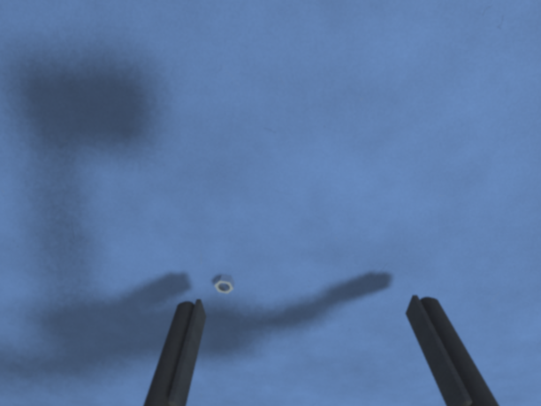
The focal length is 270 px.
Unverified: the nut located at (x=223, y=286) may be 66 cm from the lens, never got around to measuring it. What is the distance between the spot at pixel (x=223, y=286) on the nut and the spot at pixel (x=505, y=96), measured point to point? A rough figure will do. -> My estimate is 15 cm.
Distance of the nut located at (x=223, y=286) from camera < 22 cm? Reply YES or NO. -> YES.
